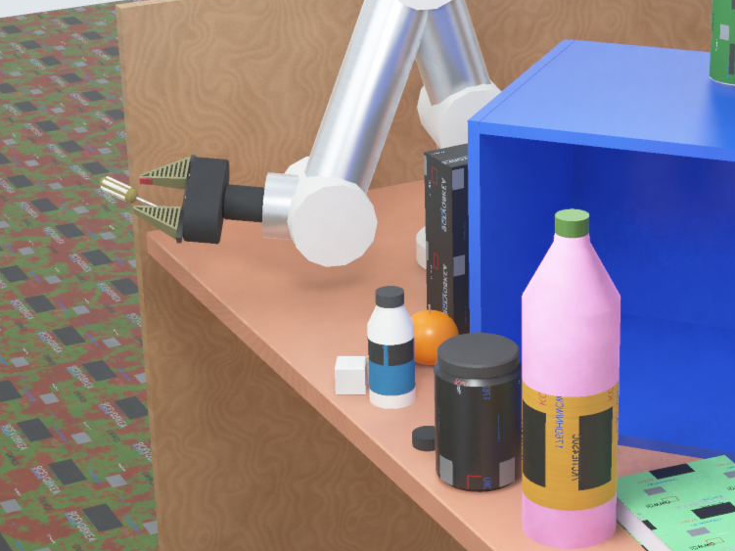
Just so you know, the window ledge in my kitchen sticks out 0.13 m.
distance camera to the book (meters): 1.9
